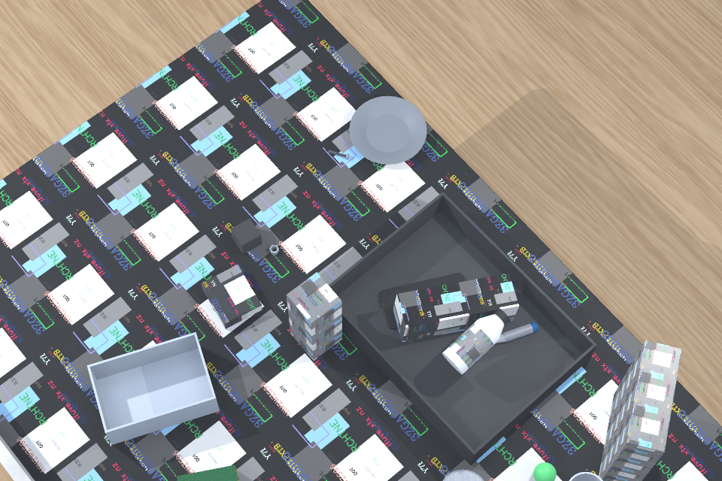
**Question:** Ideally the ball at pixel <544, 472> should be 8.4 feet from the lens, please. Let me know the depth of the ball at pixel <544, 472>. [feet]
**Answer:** It's roughly 7.9 feet from the lens.

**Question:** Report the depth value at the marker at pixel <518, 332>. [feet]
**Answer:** Its depth is about 8.3 feet.

